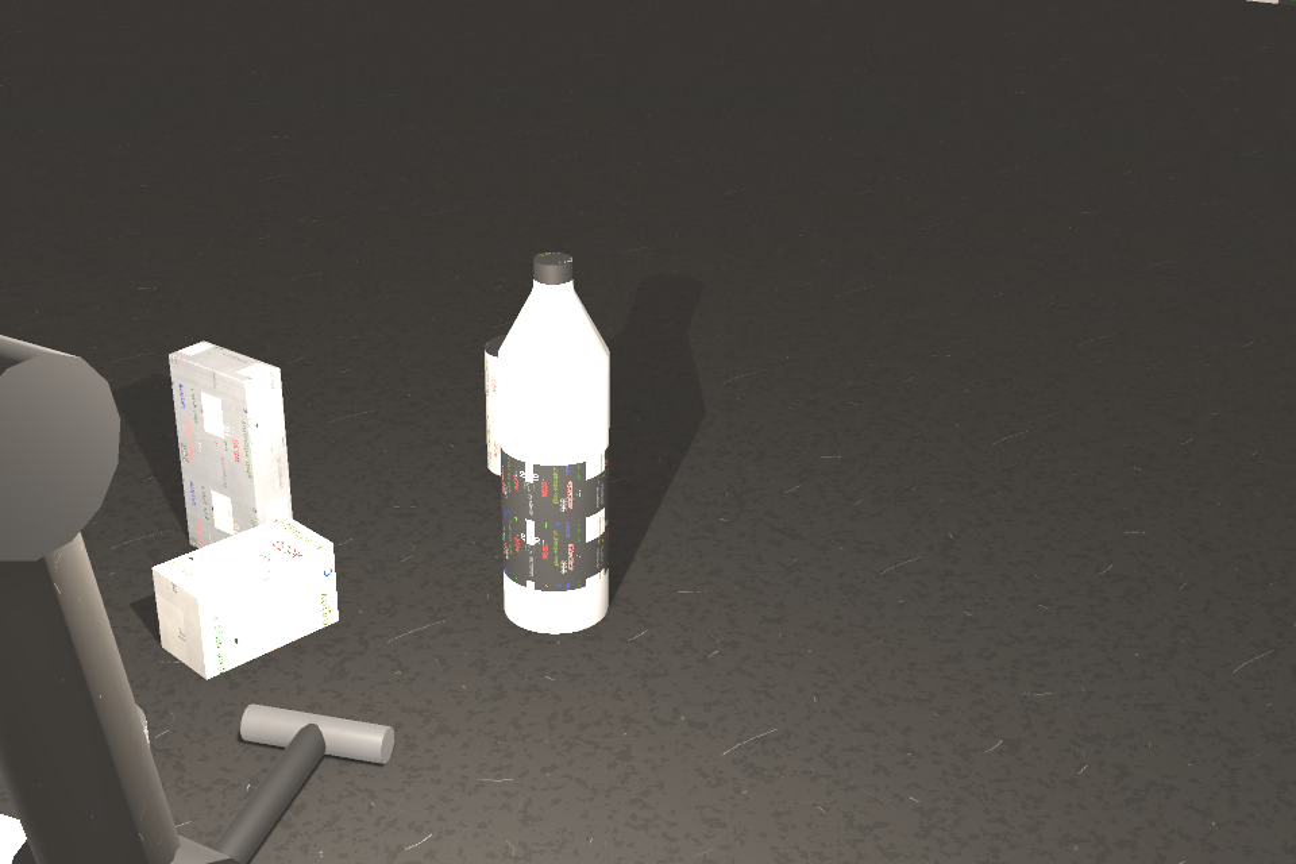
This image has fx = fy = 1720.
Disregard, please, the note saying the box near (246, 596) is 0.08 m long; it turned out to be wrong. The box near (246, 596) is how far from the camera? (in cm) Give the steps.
Real size: about 14.7 cm
Edge pixels: (159, 631), (334, 563)
Apparent size = sqrt((334 - 159)^2 + (631 - 563)^2) = 188 px
Depth = focal length * real size / apparent size = 1720 * 14.7 / 188 = 134.5 cm
